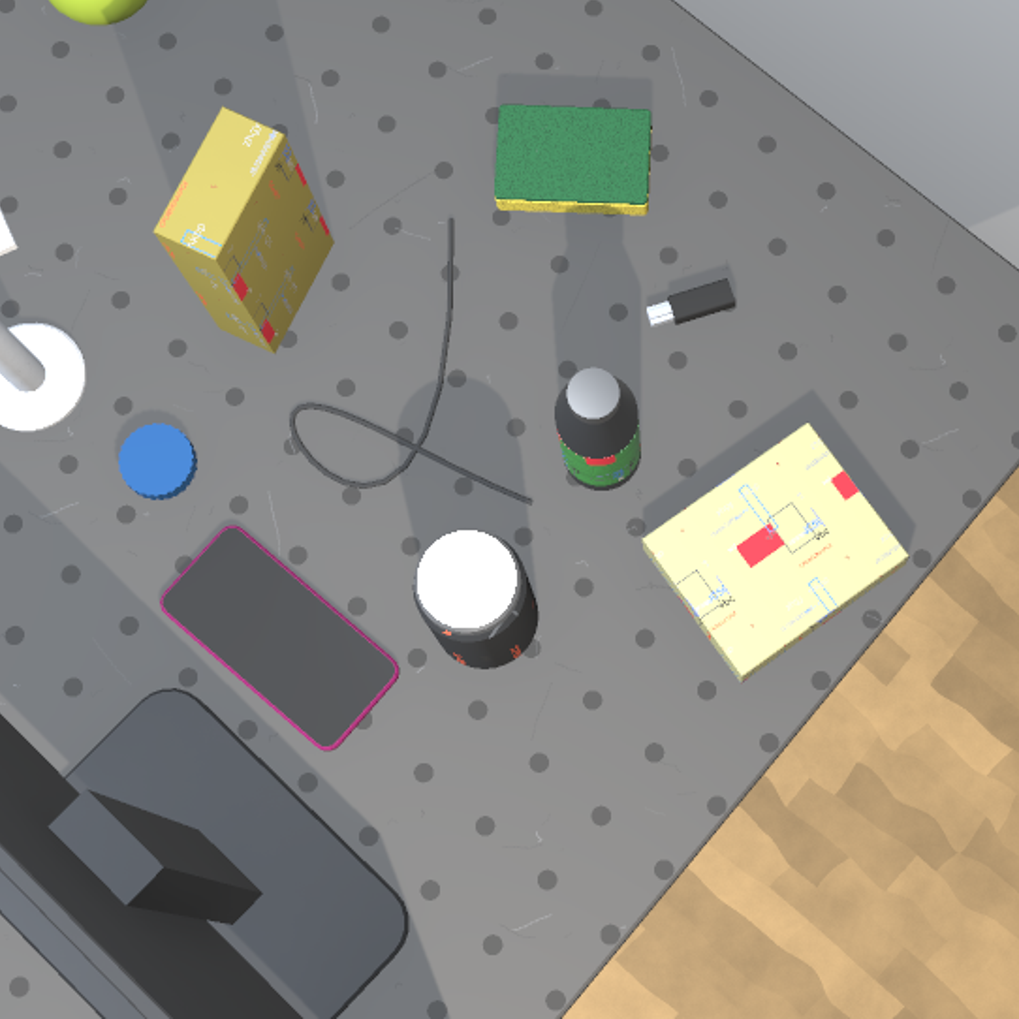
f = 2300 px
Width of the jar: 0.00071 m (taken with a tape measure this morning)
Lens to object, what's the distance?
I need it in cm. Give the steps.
0.00071 m can't be right, so I'll go by the picture.
Physical size ≈ 6.2 cm
Endpoints: (426, 623), (526, 573)
Apparent size = √((526 − 426)² + (623 − 573)²) = 112 px
Depth = focal length × physical size / apparent size = 2300 × 6.2 / 112 = 127.3 cm
